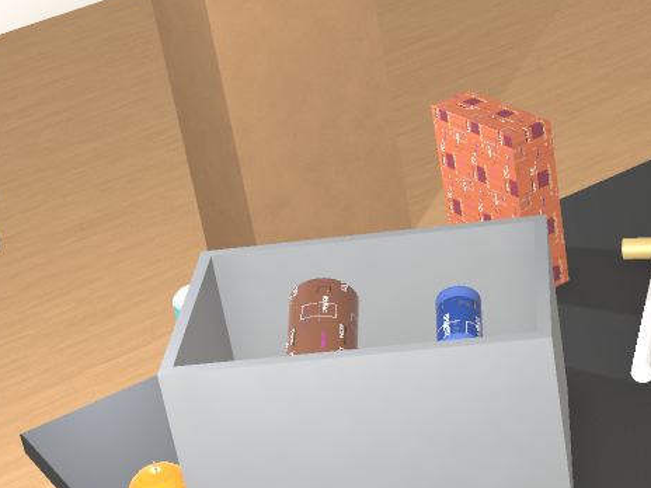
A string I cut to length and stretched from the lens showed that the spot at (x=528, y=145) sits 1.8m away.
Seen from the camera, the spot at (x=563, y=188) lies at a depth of 3.8m.
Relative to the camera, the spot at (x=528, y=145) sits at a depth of 1.8m.
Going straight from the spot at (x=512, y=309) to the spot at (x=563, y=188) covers 2.2m.
